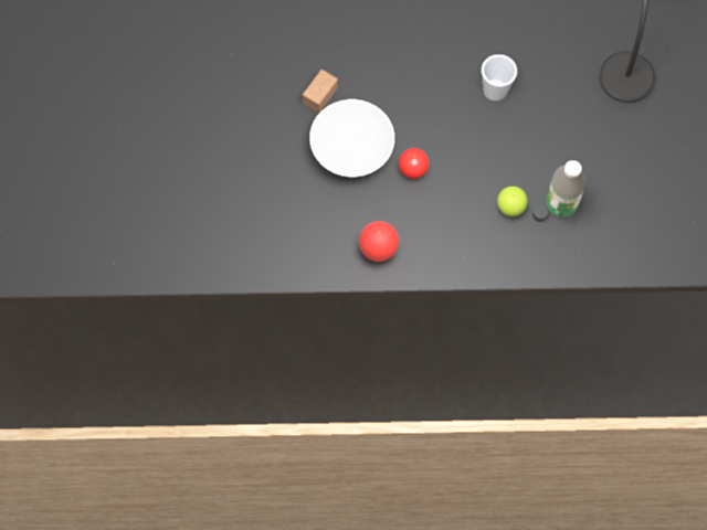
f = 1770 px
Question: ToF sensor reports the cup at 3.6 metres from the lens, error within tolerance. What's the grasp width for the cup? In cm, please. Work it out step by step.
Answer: Depth = 360.0 cm (from the question)
Edges: (483, 77), (514, 77)
Size in the image = 514 - 483 = 31 px
Actual size = depth * size in the image / focal length = 360.0 * 31 / 1770 = 6.3 cm
